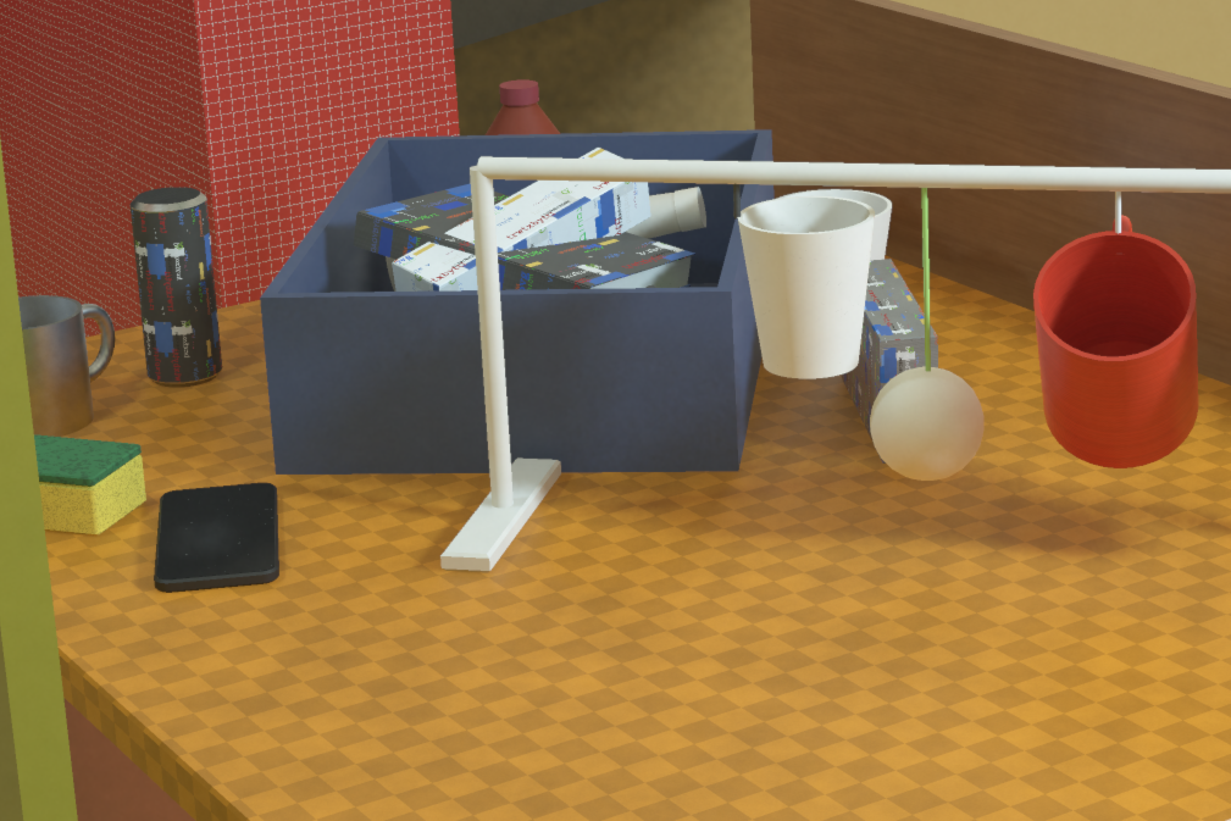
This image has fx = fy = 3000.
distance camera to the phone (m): 1.82
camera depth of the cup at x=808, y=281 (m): 1.72
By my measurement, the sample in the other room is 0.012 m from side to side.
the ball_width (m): 0.07
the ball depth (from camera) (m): 1.73
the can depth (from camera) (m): 2.09
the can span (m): 0.14
